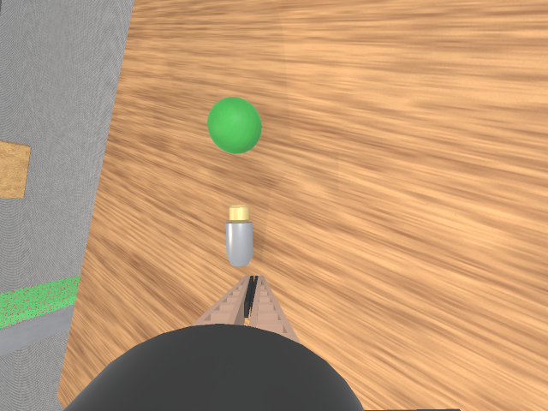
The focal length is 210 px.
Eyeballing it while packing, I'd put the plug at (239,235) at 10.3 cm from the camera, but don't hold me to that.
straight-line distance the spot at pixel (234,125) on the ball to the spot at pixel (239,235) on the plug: 7.7 cm
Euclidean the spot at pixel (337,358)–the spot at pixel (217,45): 27.1 cm
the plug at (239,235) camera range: 15.5 cm
